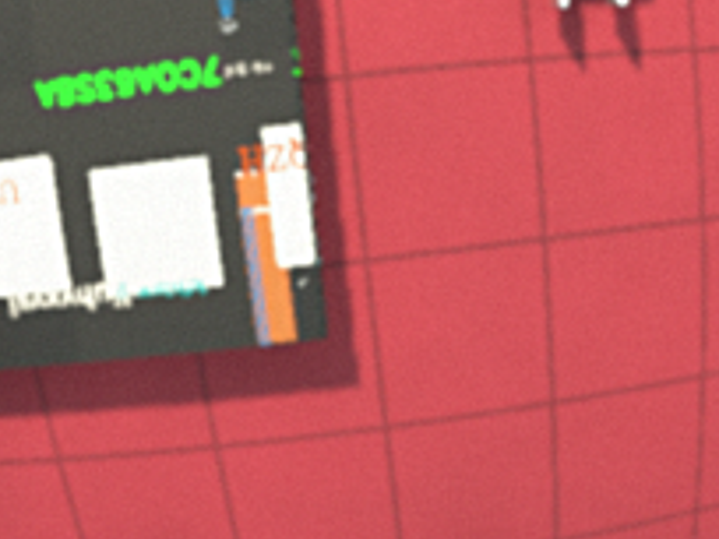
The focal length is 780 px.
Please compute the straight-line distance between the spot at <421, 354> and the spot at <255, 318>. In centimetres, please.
3.9cm.

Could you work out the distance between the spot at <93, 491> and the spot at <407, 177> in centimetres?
10.4cm.

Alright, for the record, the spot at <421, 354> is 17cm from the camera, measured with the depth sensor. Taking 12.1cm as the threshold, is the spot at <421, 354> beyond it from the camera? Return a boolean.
True

